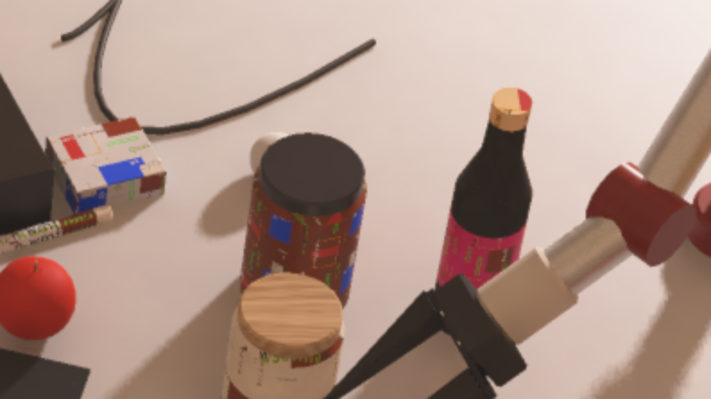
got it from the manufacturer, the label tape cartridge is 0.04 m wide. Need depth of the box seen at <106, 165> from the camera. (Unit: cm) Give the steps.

True size ≈ 8.6 cm
Endpoints: (55, 177), (154, 154)
Apparent size = √((154 - 55)² + (177 - 154)²) = 102 px
Focal length ≈ 3520 px
Distance = focal length · true size / apparent size = 3520 · 8.6 / 102 = 296.8 cm
